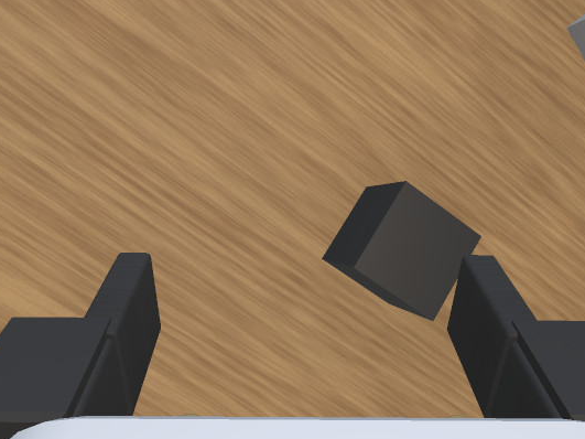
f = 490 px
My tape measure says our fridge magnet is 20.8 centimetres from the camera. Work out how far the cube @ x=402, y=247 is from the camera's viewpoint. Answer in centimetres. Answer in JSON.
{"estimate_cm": 13.4}
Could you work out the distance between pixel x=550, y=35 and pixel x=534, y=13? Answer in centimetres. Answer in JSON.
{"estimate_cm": 1}
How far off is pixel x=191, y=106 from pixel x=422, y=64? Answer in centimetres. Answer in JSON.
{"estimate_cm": 7.9}
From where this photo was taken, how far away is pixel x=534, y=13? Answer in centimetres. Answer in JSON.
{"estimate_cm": 17.6}
